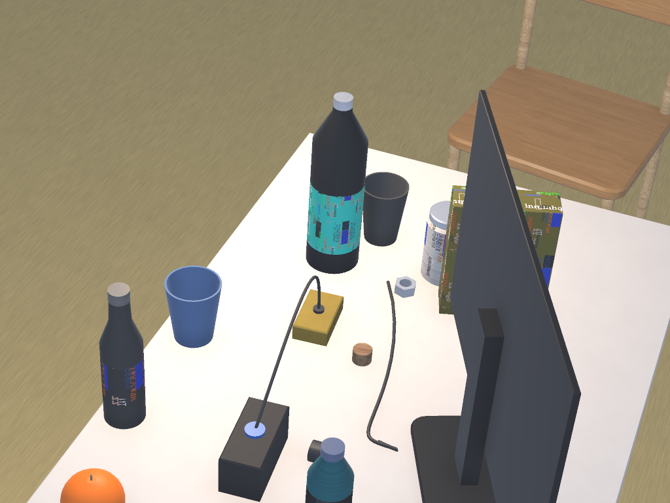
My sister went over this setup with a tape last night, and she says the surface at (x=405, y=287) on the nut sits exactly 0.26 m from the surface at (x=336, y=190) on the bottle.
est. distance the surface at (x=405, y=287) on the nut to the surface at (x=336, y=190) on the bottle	0.26 m.
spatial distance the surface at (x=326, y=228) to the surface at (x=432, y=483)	0.65 m.
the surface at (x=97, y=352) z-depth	4.15 m.
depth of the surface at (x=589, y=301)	2.9 m.
